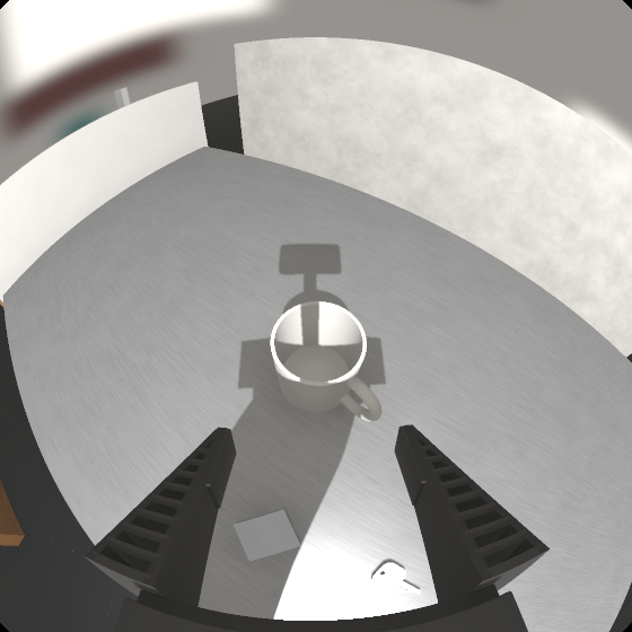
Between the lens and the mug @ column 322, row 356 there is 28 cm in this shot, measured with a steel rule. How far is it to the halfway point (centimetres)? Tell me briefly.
Going by the figure you gave, it's 14 cm.
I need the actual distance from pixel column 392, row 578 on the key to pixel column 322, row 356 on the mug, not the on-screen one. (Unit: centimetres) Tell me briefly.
Straight line: 23.4 cm.
